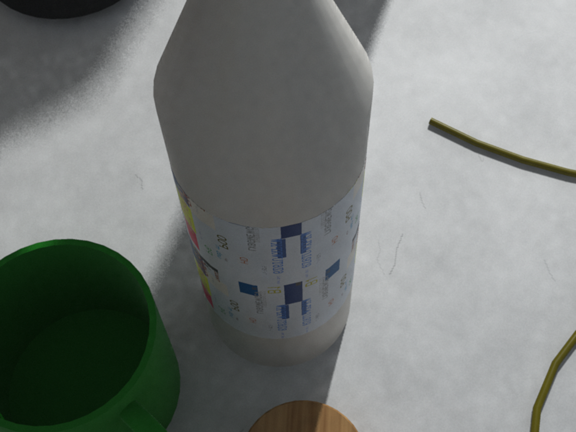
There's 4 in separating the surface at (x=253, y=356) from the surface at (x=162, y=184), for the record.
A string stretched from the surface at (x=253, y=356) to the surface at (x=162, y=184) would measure 4 in.
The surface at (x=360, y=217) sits 16 in from the camera.
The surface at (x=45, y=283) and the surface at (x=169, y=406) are 3 in apart.
